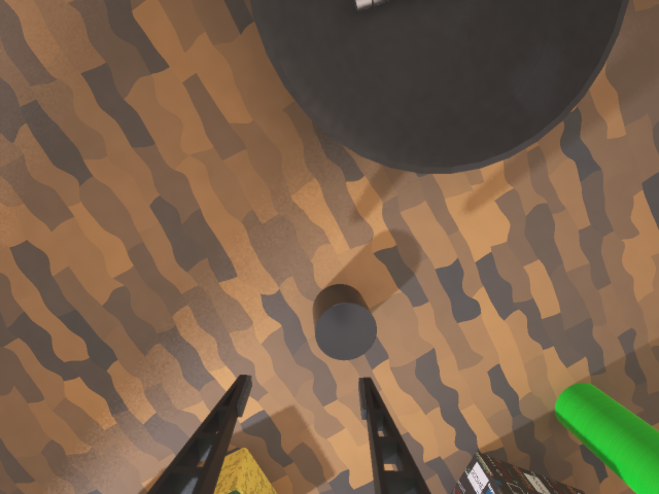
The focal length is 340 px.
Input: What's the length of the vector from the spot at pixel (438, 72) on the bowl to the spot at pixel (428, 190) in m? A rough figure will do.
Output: approx. 0.07 m
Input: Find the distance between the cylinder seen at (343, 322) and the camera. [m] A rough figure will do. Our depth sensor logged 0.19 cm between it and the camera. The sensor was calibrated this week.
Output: Roughly 0.19 m. The 0.19 cm figure must have the wrong number or unit.
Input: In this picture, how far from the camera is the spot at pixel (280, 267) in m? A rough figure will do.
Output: approx. 0.21 m
